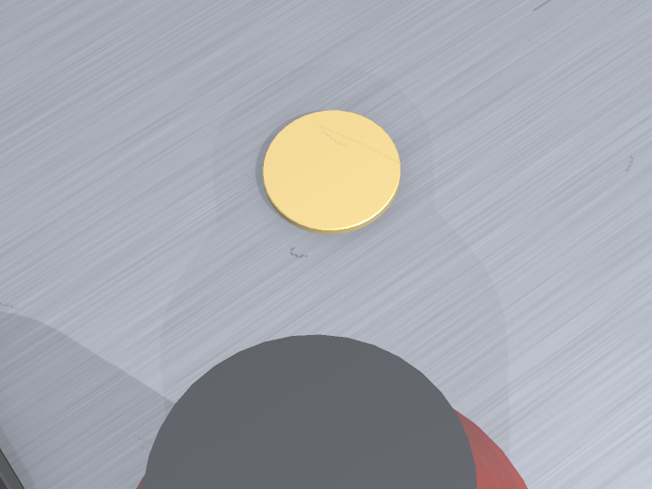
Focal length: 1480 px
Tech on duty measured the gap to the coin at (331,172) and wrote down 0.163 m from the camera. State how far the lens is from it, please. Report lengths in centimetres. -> 16.3 cm.
